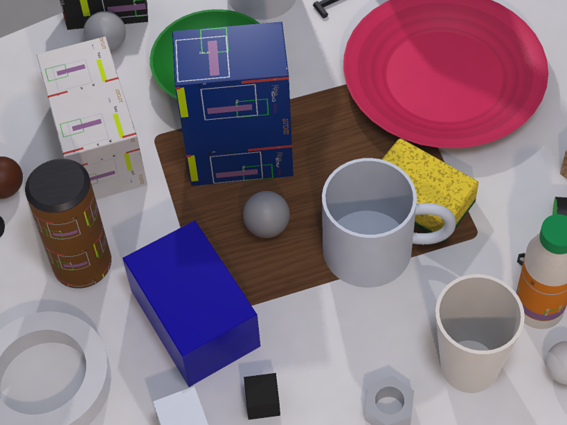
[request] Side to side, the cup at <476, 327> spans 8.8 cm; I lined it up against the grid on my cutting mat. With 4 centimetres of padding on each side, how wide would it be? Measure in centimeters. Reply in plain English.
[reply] That would be 16.8 centimetres.
